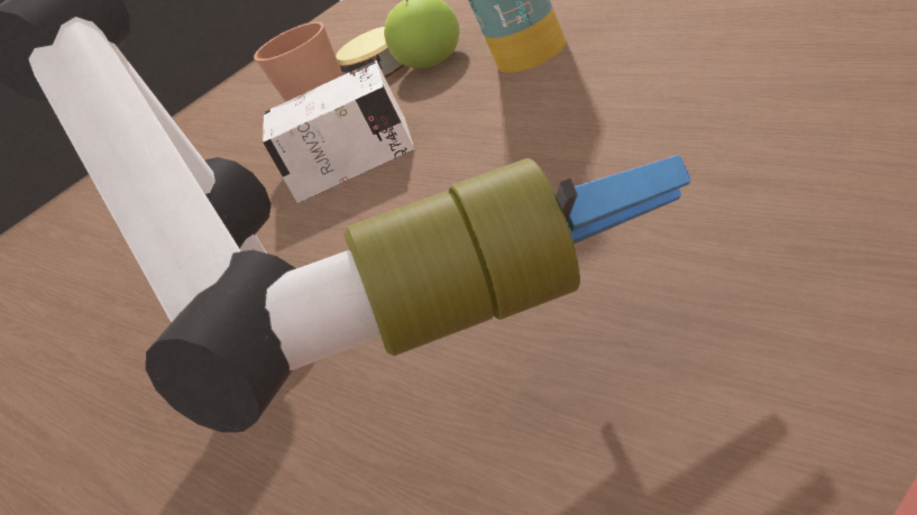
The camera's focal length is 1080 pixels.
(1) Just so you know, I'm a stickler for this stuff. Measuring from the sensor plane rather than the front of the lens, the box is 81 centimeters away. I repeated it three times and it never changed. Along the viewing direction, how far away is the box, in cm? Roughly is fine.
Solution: 81 centimeters.
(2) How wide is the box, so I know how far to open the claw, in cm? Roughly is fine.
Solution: 10 centimeters.
